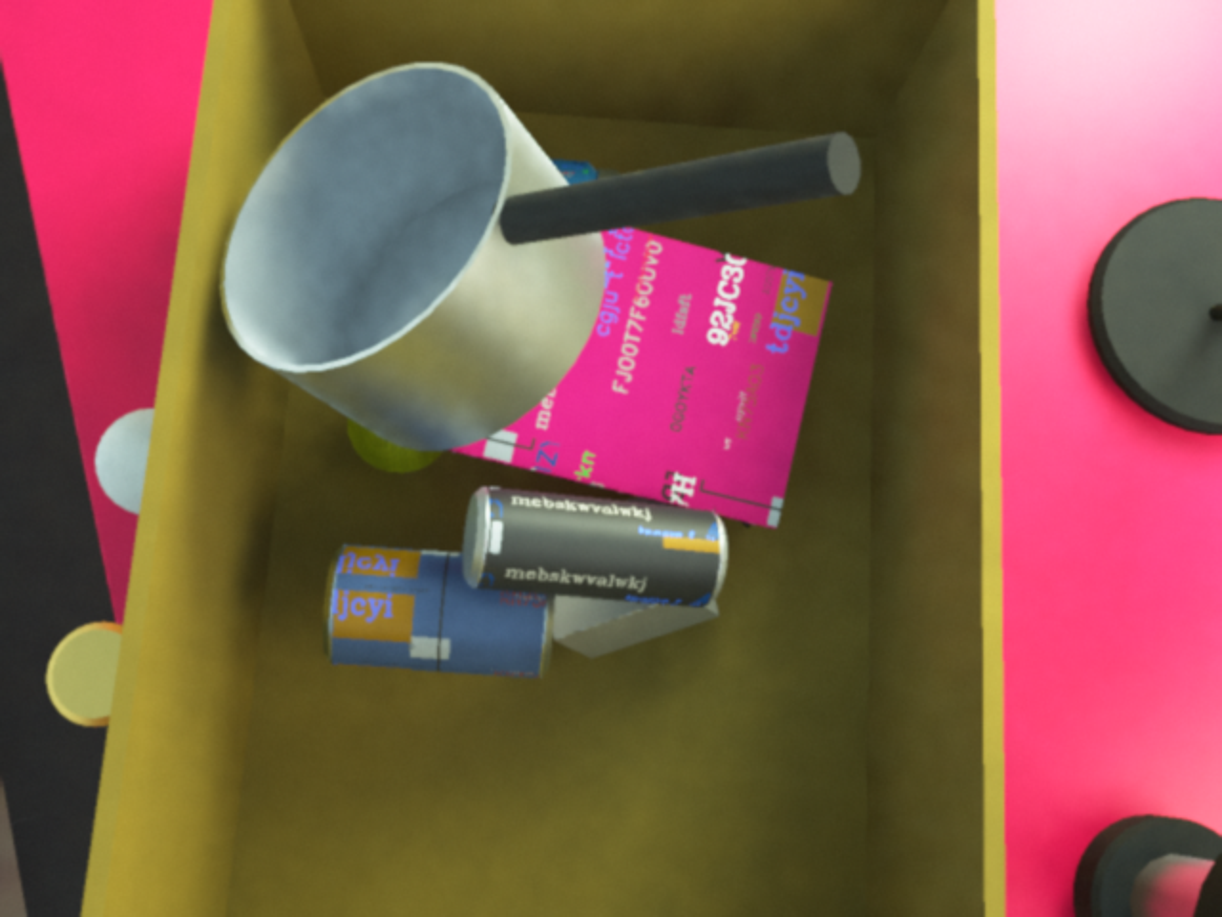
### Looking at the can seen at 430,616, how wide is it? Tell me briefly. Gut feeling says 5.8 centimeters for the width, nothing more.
The width of the can seen at 430,616 is 6.5 centimeters.

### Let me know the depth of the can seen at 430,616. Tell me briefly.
The range from the camera to the can seen at 430,616 is 66.2 centimeters.

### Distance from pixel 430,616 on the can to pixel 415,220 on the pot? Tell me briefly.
Between pixel 415,220 on the pot and pixel 430,616 on the can, the distance is 22.4 centimeters.

